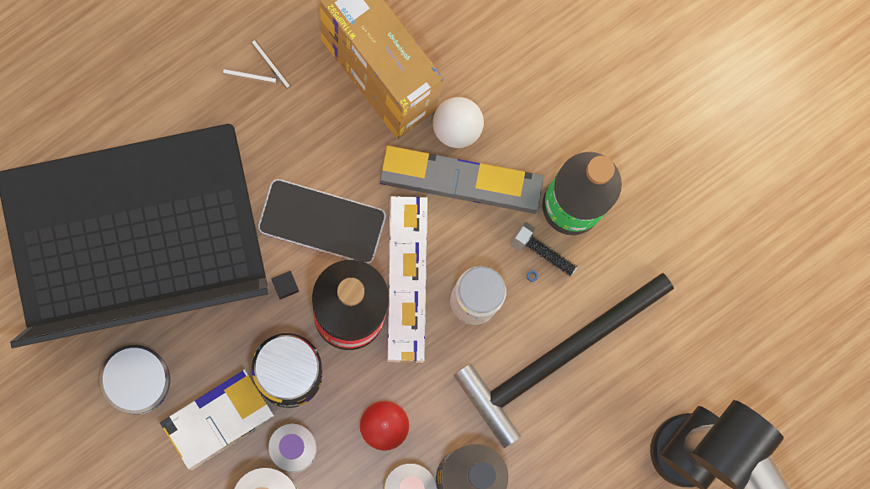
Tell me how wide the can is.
Width-wise, the can comes in at 0.3 ft.
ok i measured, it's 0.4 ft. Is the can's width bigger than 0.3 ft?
yes
